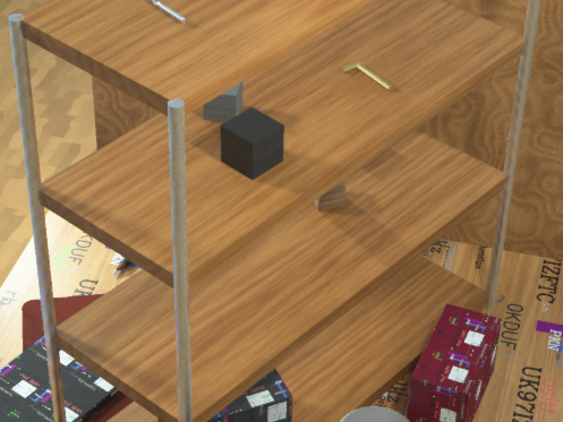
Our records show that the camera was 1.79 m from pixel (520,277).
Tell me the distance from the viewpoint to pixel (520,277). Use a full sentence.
The scene depth at pixel (520,277) is 1.79 m.

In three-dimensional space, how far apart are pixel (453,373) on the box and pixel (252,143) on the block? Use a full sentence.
The Euclidean distance from pixel (453,373) on the box to pixel (252,143) on the block measures 0.4 m.

